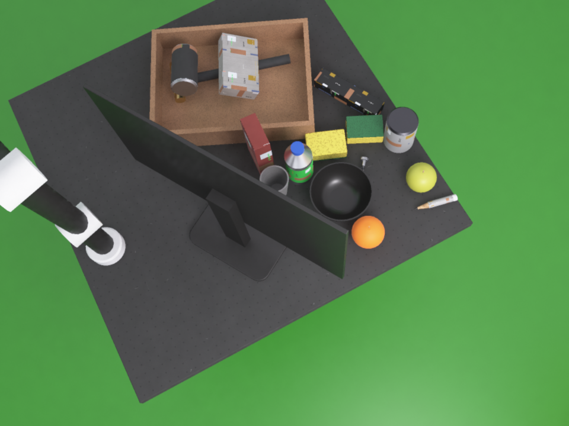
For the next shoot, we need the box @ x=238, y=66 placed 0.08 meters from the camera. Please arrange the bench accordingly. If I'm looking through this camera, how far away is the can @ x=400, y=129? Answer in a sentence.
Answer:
Its depth is about 1.51 meters.
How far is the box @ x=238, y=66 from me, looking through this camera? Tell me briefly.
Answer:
Roughly 1.65 meters.
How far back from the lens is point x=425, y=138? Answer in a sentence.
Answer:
It's 2.42 meters away.
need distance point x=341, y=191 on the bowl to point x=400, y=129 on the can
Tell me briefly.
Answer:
Close to 0.21 meters.
